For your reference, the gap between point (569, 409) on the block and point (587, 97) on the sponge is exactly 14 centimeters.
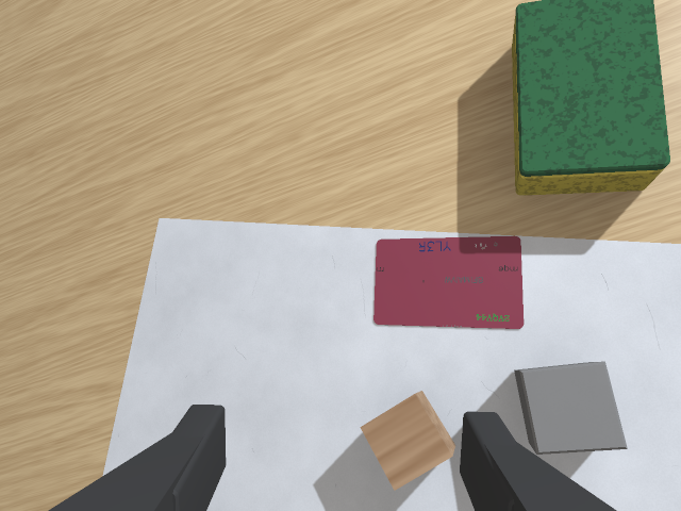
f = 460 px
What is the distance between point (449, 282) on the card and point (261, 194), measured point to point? Straight line: 12.8 centimeters.
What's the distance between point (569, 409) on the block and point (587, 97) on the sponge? Straight line: 14 centimeters.
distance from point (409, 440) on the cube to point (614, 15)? Straight line: 22 centimeters.
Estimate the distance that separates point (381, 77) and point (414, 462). Straight line: 21.7 centimeters.
